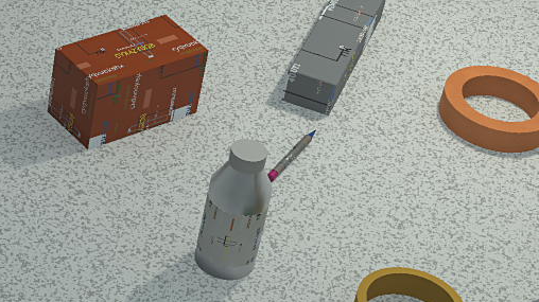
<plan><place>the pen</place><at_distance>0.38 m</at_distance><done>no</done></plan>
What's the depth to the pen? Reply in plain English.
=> Seen from the camera, the pen lies at a depth of 1.66 m.
